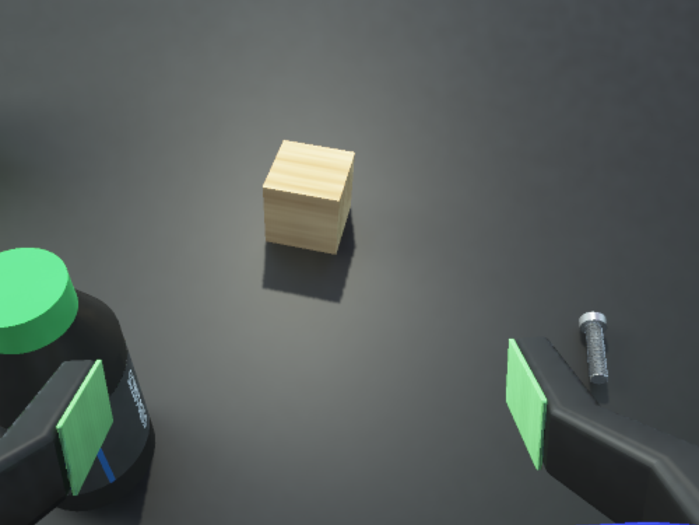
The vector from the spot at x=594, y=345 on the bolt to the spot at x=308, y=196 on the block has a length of 15.1 cm.
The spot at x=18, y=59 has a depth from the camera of 45.4 cm.
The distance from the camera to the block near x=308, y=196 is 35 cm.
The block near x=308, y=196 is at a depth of 35 cm.
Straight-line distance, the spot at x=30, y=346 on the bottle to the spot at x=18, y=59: 36.8 cm.
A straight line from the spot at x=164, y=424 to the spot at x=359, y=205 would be 17.6 cm long.
